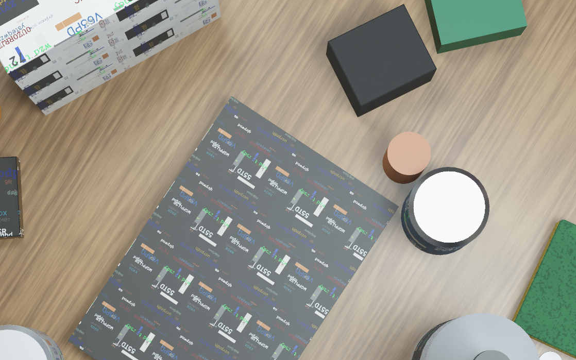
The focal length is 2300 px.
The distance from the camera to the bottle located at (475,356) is 5.5 ft.
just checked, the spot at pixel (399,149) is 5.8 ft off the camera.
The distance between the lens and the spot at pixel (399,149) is 5.8 ft.
